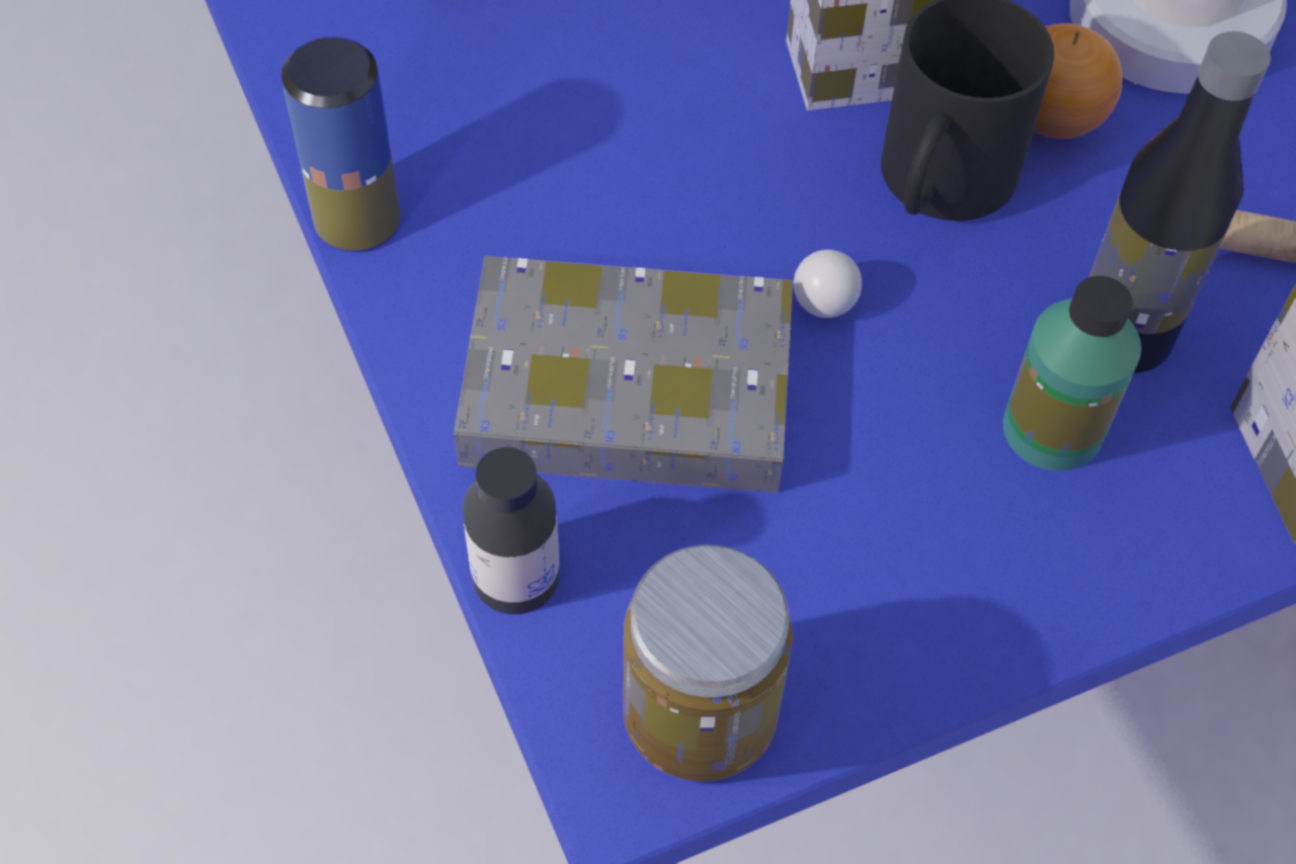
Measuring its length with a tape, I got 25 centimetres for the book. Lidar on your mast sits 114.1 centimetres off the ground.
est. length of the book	25 centimetres.
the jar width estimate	10.7 centimetres.
